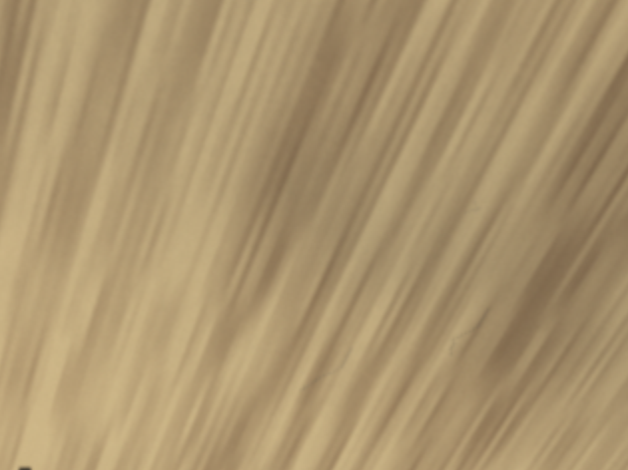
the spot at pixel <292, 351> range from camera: 9 in
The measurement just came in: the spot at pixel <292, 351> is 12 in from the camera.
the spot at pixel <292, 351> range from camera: 12 in
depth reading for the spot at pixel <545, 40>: 10 in
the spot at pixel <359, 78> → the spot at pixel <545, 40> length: 2 in
